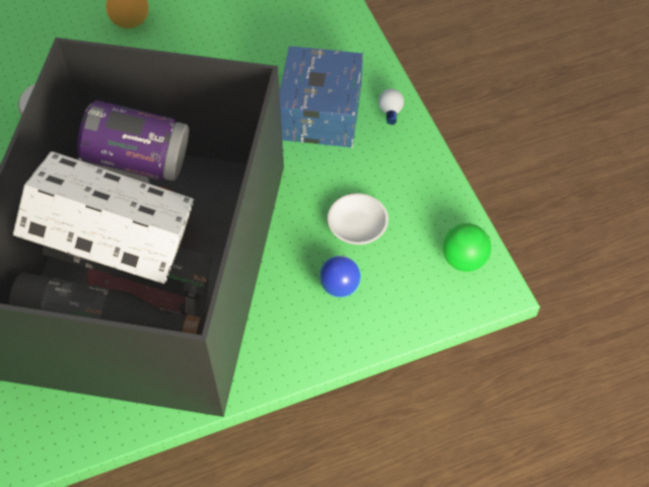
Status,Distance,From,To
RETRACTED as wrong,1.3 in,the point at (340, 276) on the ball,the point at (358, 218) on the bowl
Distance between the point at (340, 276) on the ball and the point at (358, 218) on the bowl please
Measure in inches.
5.4 in

